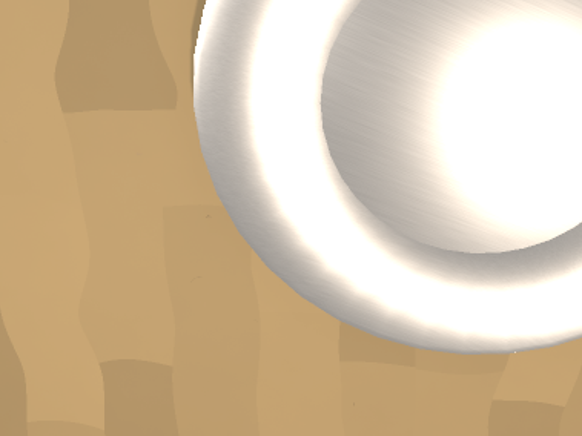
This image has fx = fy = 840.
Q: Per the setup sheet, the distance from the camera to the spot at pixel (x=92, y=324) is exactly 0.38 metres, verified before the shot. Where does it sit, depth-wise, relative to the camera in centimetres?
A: 38 cm
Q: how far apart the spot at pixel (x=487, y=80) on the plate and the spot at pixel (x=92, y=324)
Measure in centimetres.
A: 19.9 cm
